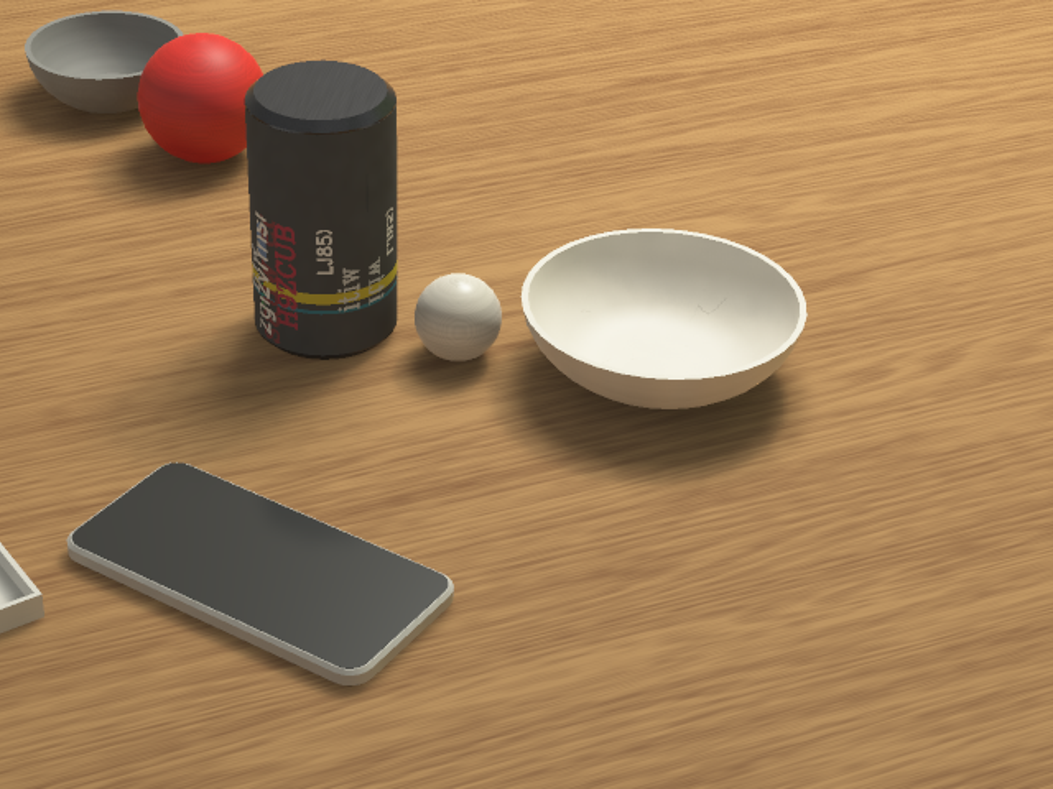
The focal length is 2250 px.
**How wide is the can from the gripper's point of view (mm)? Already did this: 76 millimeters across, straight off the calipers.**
76 millimeters

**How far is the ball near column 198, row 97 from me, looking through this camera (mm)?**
1351 millimeters

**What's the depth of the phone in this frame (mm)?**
1057 millimeters

